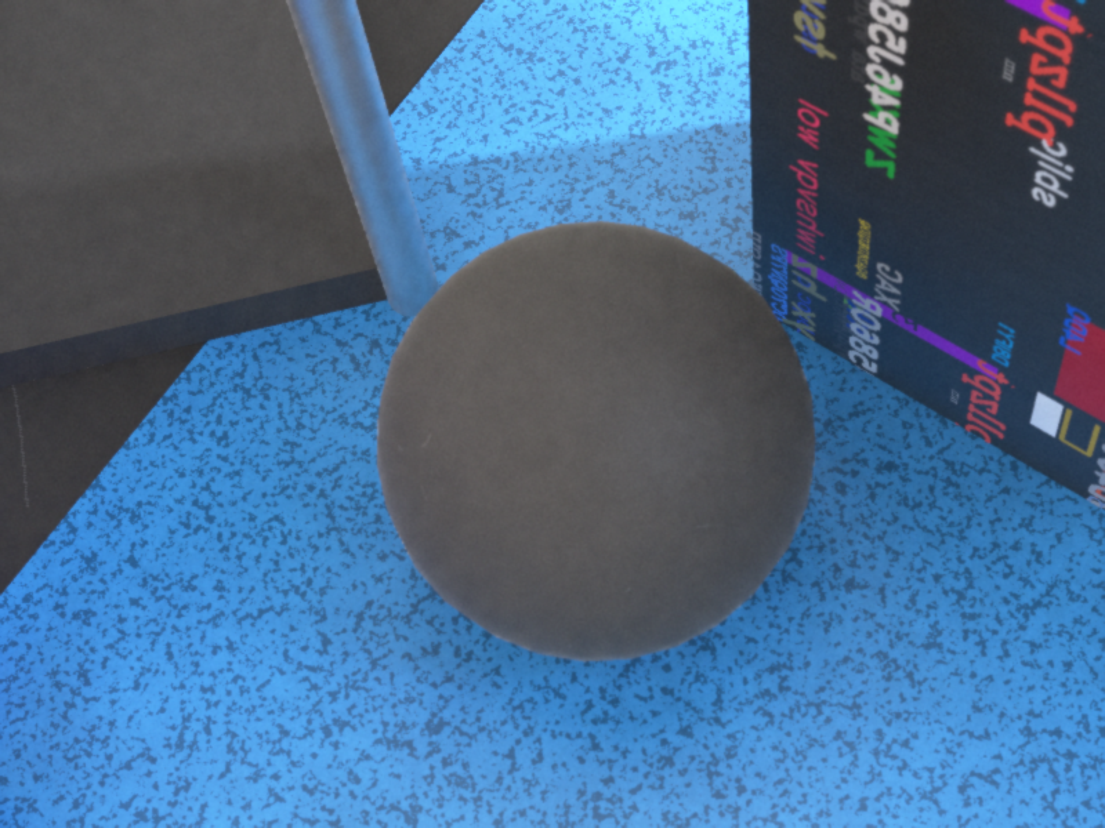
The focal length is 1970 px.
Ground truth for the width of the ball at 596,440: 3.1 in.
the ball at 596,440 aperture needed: 3.1 in
